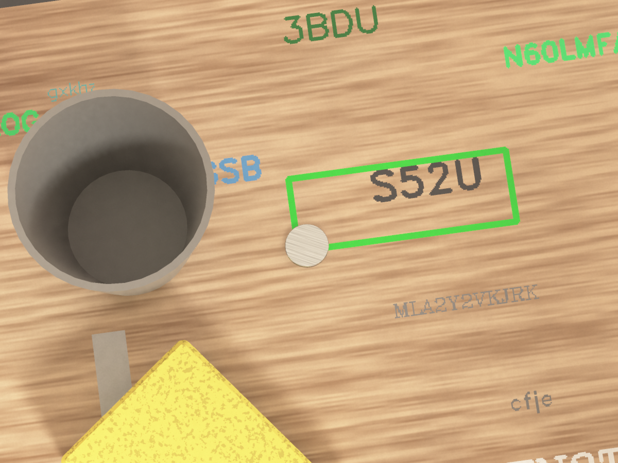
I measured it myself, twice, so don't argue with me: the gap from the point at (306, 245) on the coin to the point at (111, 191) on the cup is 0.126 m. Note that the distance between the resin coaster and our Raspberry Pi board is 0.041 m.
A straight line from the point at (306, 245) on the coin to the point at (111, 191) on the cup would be 0.126 m long.
